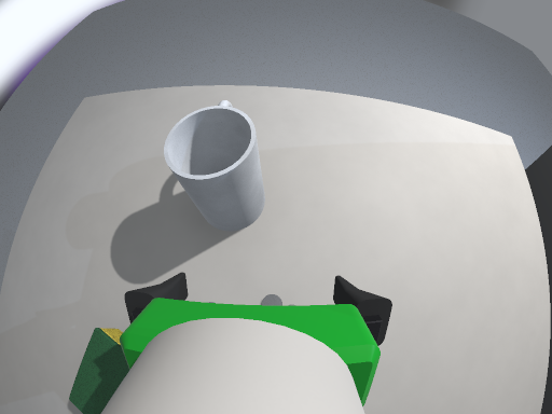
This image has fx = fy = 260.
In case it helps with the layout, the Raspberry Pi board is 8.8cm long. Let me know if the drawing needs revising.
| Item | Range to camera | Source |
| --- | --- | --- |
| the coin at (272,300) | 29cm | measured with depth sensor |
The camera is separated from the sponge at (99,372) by 20cm.
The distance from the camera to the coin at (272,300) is 29cm.
